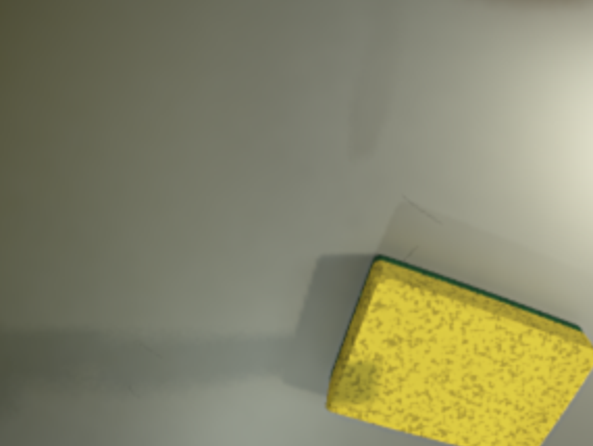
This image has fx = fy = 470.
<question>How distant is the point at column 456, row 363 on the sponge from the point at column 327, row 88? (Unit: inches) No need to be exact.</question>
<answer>5 inches</answer>
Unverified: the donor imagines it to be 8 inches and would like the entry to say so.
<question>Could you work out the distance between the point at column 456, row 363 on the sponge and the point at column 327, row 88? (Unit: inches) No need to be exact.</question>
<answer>5 inches</answer>
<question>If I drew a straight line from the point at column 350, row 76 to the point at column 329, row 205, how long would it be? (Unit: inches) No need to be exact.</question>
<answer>2 inches</answer>
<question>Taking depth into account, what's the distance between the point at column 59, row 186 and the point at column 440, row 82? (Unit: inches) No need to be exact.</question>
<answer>7 inches</answer>
